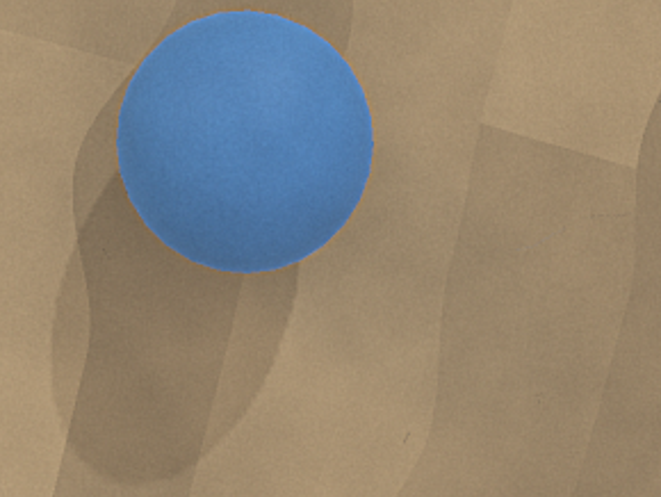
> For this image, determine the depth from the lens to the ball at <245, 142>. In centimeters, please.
around 17.9 centimeters
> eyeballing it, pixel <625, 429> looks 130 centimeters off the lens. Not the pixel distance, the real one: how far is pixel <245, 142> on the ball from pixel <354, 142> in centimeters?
around 2.5 centimeters
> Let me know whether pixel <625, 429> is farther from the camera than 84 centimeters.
no
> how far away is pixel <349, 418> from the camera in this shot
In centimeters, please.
around 24.6 centimeters
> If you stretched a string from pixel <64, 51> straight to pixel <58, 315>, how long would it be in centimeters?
around 6.5 centimeters
